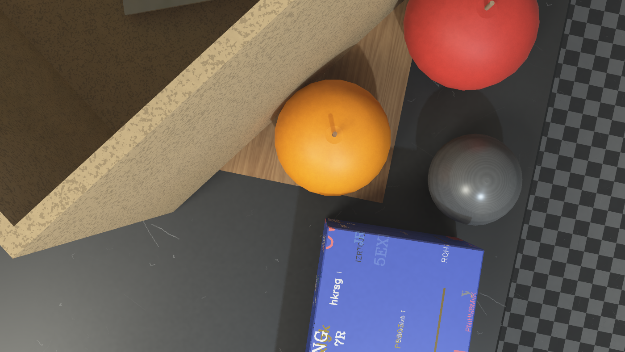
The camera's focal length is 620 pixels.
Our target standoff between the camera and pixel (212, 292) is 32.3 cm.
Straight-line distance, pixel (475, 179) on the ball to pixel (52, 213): 24 cm.
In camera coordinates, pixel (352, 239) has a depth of 34.6 cm.
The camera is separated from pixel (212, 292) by 41.2 cm.
